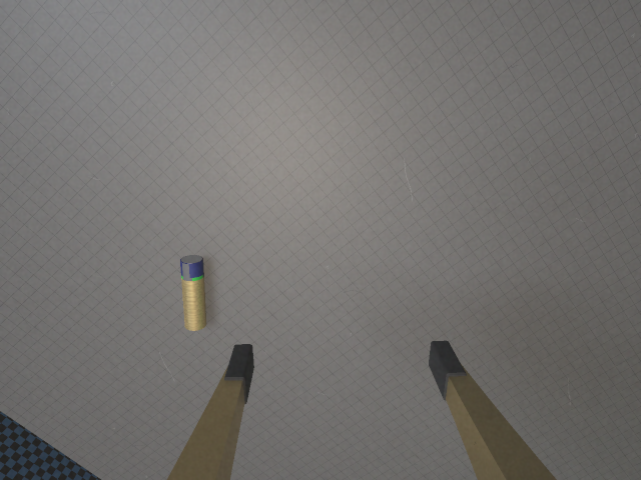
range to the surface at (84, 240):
25 cm.
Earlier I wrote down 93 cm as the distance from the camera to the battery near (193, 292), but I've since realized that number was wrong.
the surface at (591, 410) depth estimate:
31 cm.
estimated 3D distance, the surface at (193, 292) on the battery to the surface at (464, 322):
19 cm.
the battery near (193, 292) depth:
25 cm.
